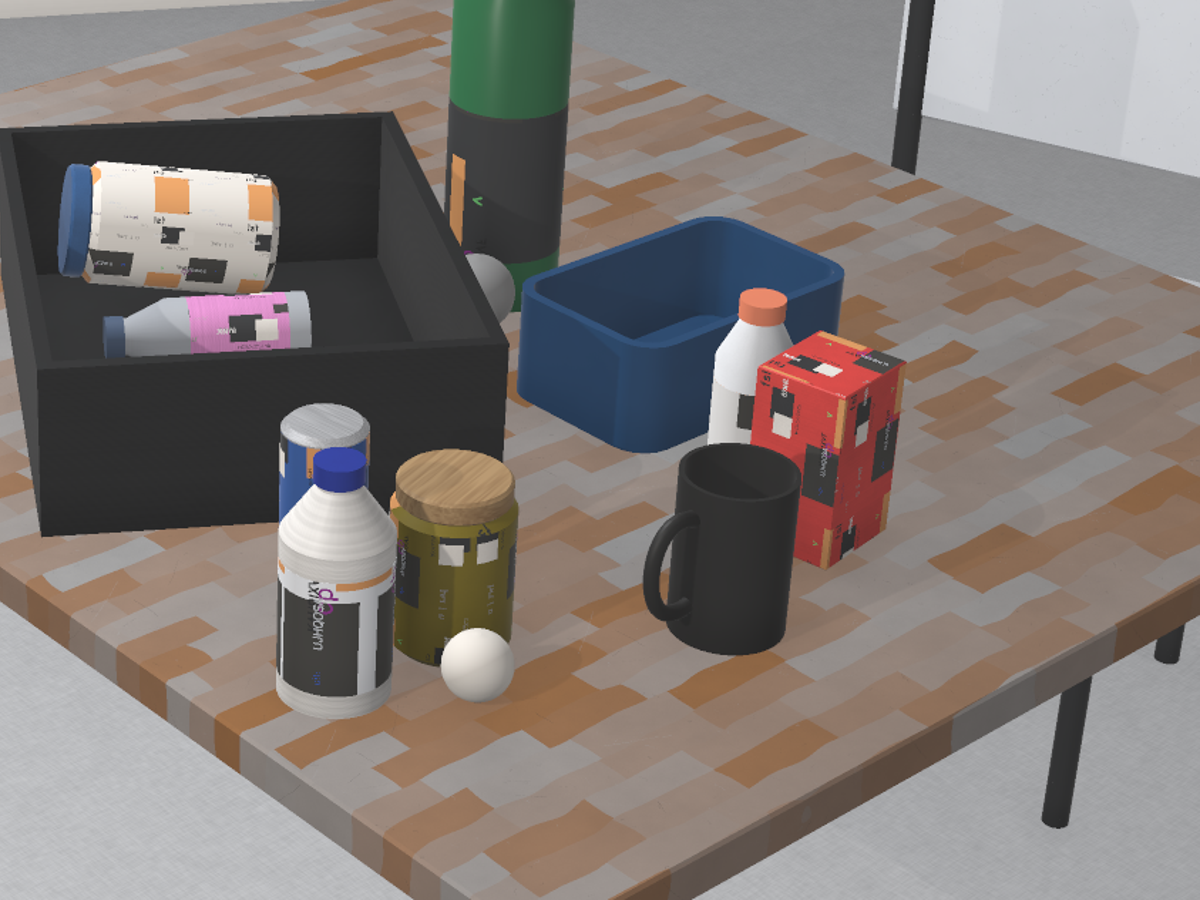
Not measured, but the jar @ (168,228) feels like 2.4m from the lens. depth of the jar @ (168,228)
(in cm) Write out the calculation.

Physical span ≈ 15.3 cm
Endpoints: (60, 219), (277, 237)
Apparent span = √((277 − 60)² + (237 − 219)²) = 218 px
Focal length ≈ 2870 px
Distance = focal length × physical span ÷ apparent span = 2870 × 15.3 ÷ 218 = 201.4 cm
